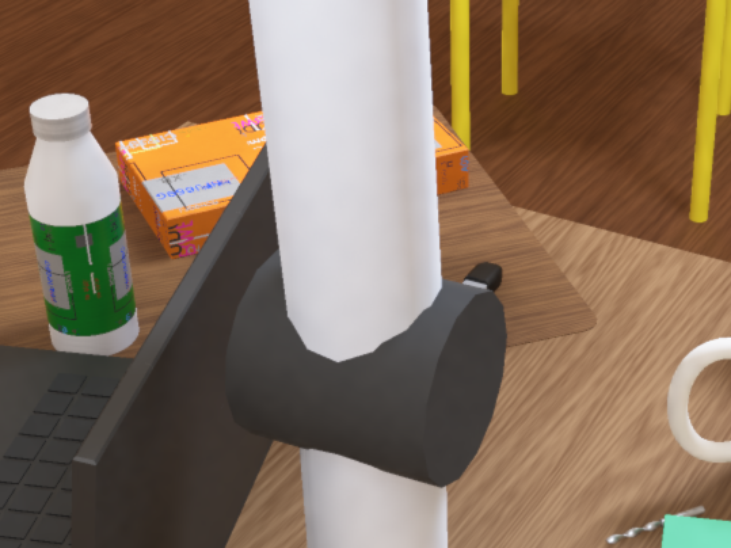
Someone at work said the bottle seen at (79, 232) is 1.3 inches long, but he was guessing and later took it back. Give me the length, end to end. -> 5.8 inches.
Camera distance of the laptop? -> 22.1 inches.
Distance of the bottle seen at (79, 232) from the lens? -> It's about 34 inches away.
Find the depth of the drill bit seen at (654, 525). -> Looks like 30.9 inches.
